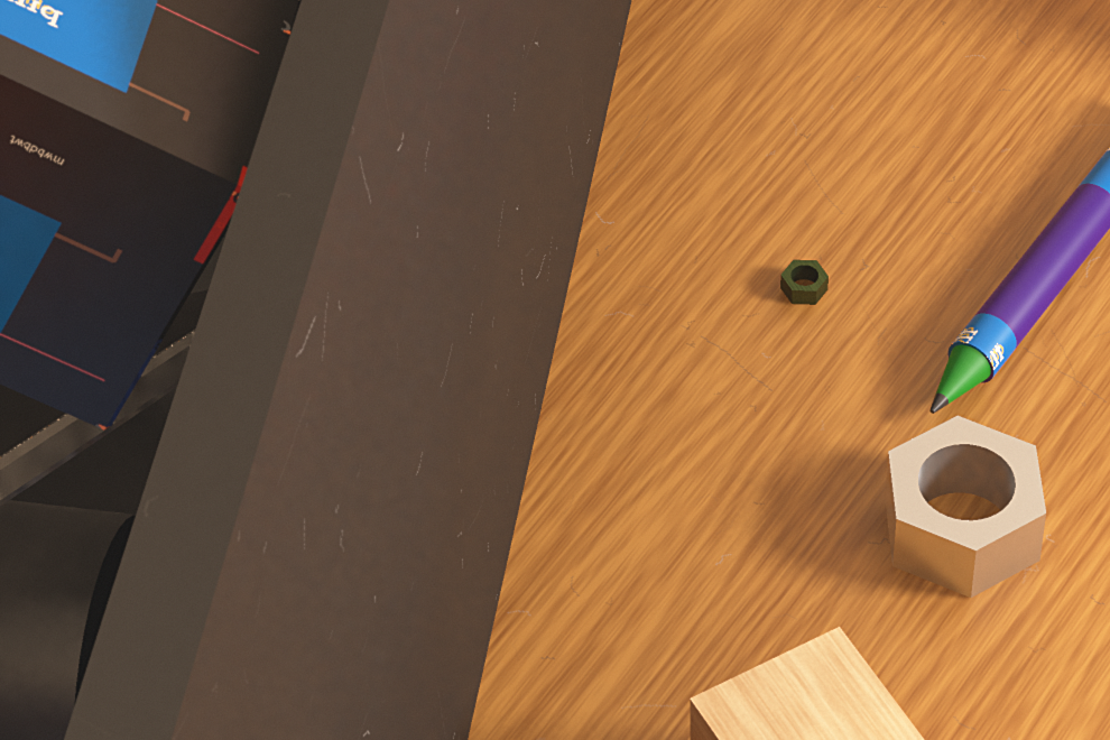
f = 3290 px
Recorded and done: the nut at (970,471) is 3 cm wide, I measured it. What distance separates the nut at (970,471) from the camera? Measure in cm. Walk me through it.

Real size = 3.0 cm (as stated)
Edge pixels: (887, 515), (1042, 497)
Size in pixels = √((1042 − 887)² + (515 − 497)²) = 156 px
Distance from the camera = focal length × real size ÷ size in pixels = 3290 × 3.0 ÷ 156 = 63.3 cm
